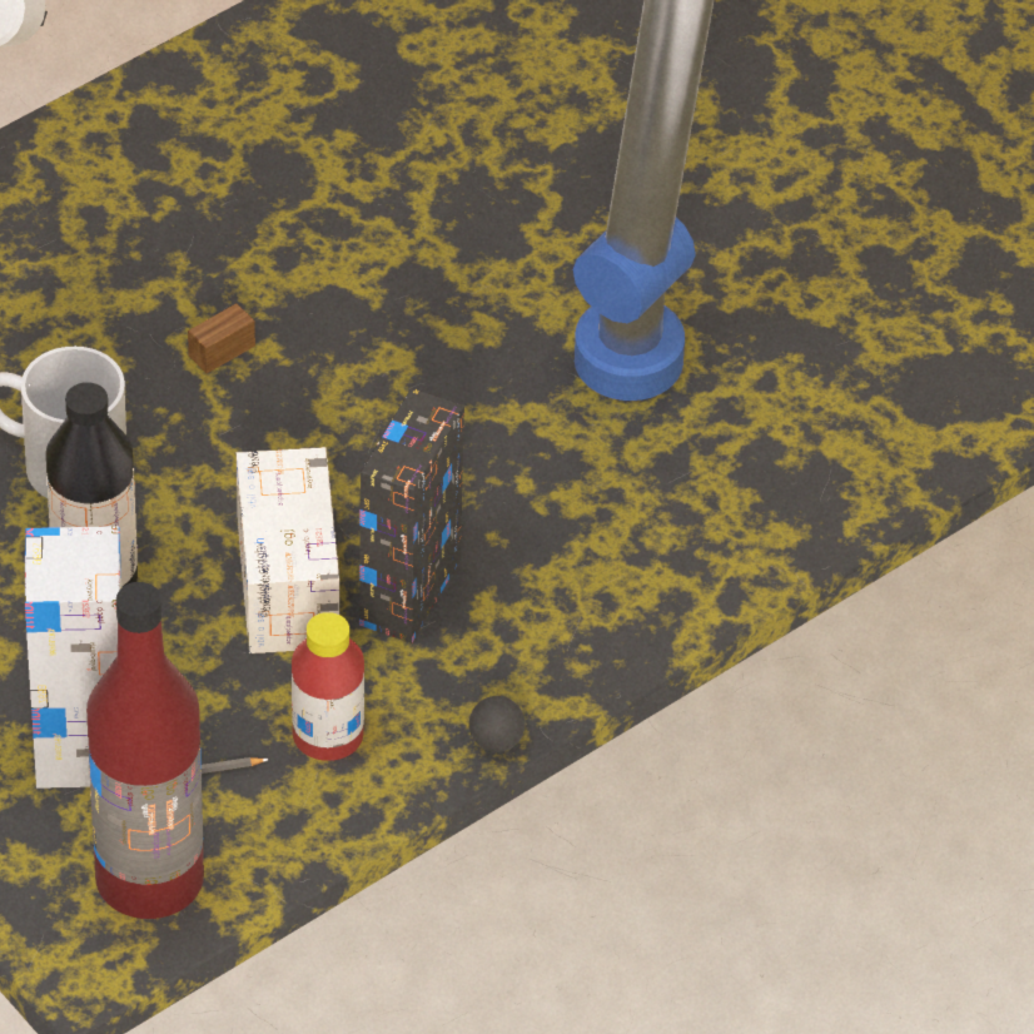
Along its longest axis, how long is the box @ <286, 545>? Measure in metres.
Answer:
about 0.14 meters
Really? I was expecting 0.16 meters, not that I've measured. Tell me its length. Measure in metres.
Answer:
about 0.14 meters
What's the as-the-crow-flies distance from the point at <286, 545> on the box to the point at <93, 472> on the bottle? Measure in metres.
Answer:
about 0.15 meters
